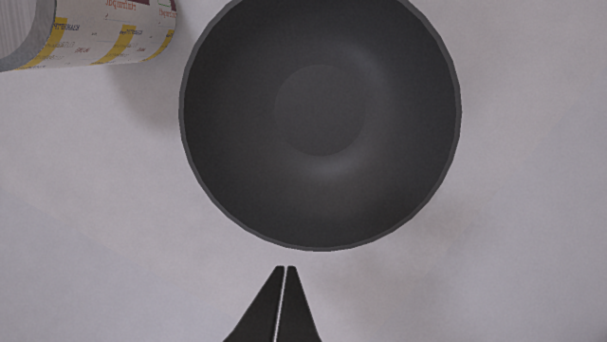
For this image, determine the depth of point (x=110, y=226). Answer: 30.7 centimeters.
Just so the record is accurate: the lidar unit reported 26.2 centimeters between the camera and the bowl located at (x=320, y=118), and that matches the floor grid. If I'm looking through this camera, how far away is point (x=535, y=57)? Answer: 24.3 centimeters.
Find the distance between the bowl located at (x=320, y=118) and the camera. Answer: 26.2 centimeters.
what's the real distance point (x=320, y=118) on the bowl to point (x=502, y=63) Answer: 12.3 centimeters.
